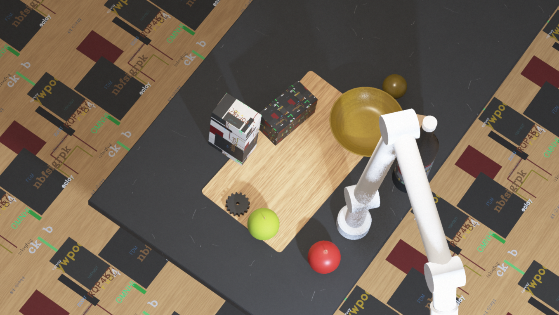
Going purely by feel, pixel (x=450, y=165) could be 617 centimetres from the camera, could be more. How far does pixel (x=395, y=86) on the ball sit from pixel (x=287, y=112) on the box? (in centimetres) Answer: 26 centimetres
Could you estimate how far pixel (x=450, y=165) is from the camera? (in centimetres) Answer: 467 centimetres
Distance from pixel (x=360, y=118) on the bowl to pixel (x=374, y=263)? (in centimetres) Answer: 65 centimetres
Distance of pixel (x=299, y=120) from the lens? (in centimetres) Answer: 396 centimetres
